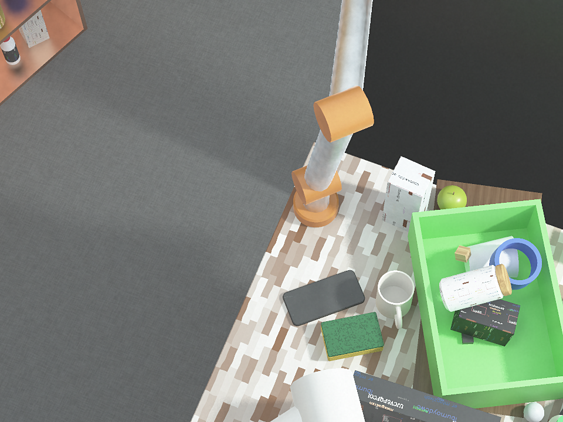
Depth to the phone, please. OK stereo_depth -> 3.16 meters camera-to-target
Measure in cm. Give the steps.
Depth = 316.0 cm (as stated)
Answer: 316.0 cm
